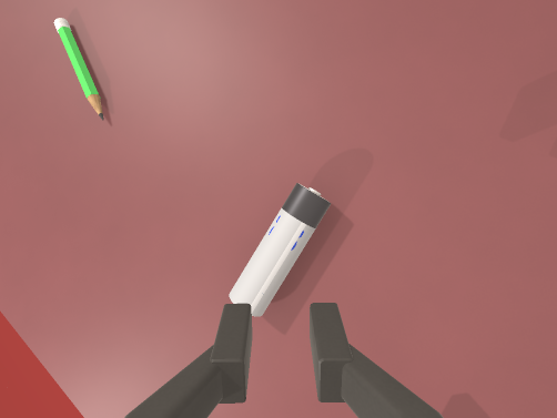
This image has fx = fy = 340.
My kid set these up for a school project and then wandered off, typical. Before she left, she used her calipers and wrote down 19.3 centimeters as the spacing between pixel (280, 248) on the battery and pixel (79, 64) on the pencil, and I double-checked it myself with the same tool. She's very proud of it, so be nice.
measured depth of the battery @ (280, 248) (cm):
16.9
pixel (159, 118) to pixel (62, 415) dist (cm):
116.7
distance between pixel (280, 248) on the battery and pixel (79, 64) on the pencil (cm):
19.3
